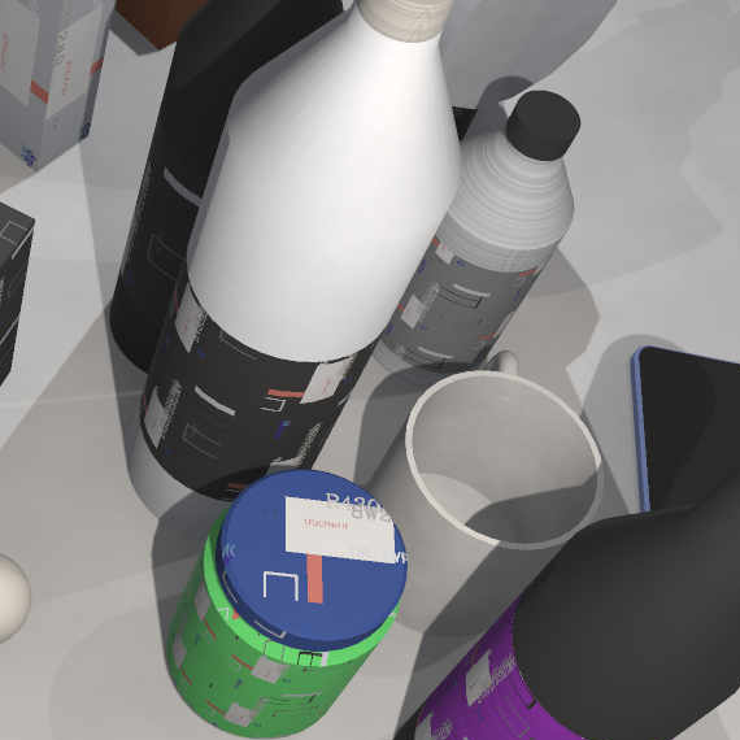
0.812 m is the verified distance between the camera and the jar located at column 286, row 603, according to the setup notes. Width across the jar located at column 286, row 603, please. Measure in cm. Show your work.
Distance from the camera ~ 81.2 cm (from the question)
Edges: (204, 543), (363, 663)
Span in the image = sqrt((363 - 204)**2 + (663 - 543)**2) = 199 px
Focal length ~ 1490 px
Actual span = distance from the camera * span in the image / focal length = 81.2 * 199 / 1490 = 10.8 cm
